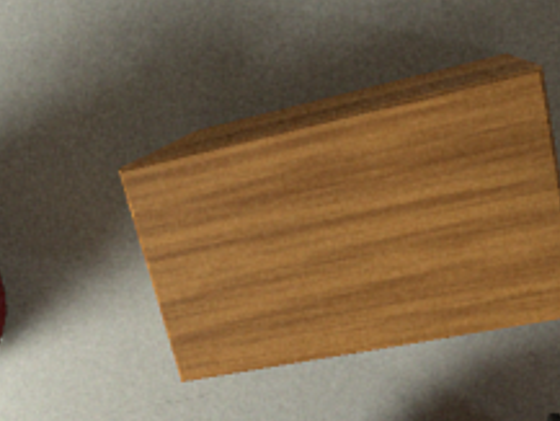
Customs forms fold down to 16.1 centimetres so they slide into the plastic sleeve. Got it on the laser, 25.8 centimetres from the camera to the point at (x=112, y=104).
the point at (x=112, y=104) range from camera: 25.8 centimetres
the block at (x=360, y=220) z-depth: 17.9 centimetres
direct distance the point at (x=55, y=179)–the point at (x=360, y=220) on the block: 12.6 centimetres
